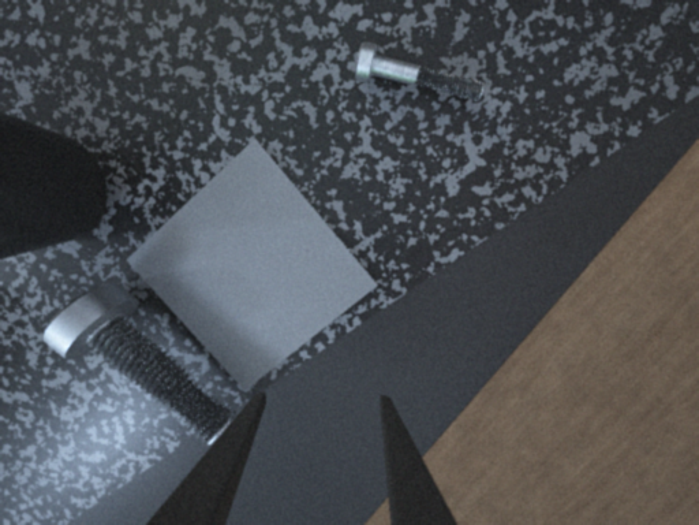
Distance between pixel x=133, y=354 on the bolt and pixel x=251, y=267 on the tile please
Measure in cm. ~6.7 centimeters
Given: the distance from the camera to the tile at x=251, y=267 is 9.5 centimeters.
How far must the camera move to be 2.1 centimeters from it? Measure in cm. 7.4 centimeters
